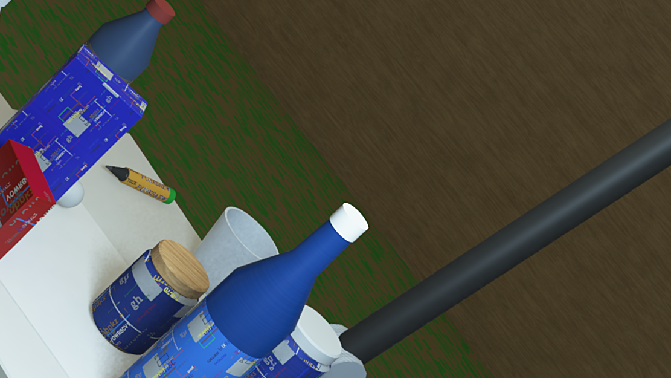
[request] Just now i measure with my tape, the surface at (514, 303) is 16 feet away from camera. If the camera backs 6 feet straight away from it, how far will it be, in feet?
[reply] 22 feet.
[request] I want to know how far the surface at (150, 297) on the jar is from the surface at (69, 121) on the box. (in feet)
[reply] Roughly 0.6 feet.
